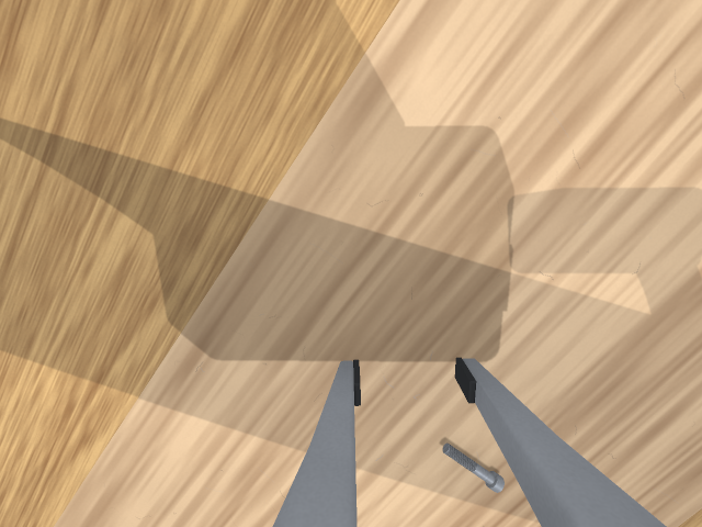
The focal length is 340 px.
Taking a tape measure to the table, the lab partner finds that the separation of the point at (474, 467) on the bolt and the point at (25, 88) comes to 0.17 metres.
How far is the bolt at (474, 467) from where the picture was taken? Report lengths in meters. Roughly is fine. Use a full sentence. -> The distance from the camera to the bolt at (474, 467) is 0.11 metres.
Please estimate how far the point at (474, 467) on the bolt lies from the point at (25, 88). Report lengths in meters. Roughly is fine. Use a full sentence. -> In the real scene, the point at (474, 467) on the bolt and the point at (25, 88) are separated by 0.17 metres, point to point.
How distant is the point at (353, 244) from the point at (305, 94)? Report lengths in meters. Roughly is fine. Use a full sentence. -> A straight line from the point at (305, 94) to the point at (353, 244) would be 0.04 metres long.
